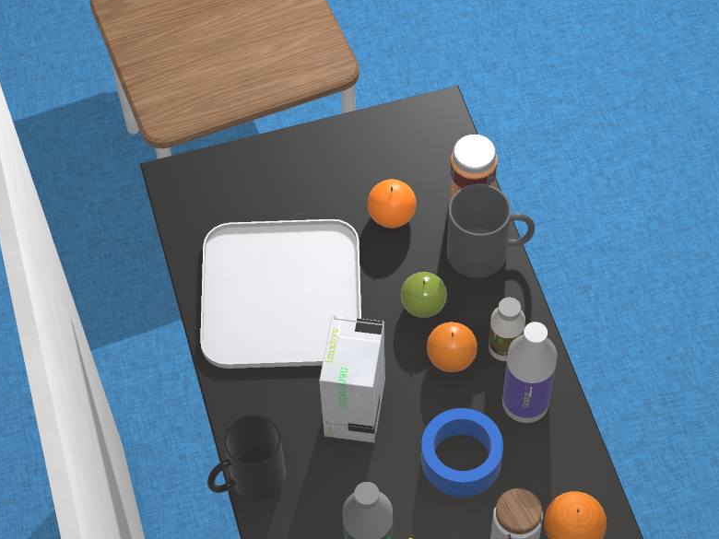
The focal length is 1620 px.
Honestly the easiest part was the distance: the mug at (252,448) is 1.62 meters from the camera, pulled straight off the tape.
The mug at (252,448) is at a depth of 1.62 meters.
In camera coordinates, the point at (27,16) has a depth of 2.83 meters.
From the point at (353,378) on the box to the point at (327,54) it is 0.9 meters.
